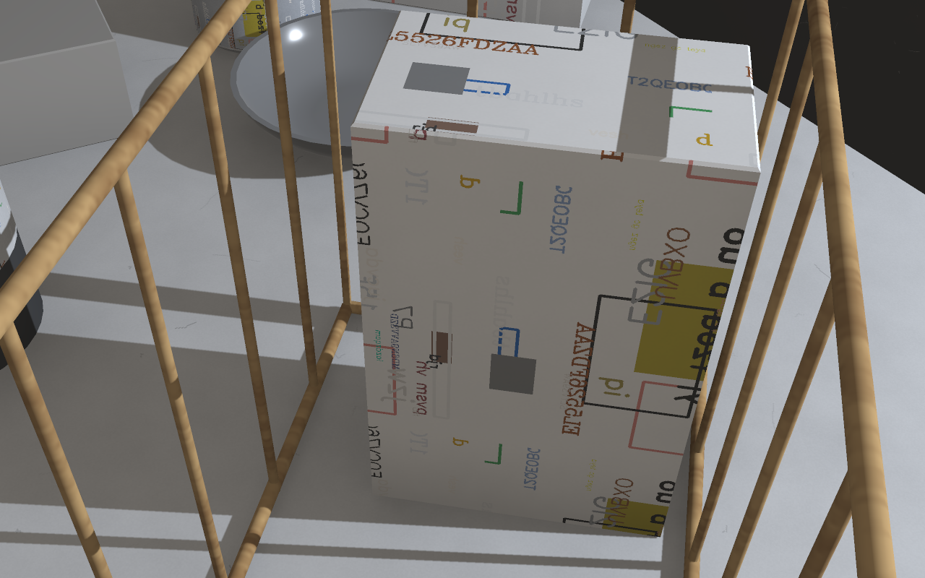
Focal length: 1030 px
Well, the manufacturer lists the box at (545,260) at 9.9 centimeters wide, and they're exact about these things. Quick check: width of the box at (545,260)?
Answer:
9.9 centimeters wide.
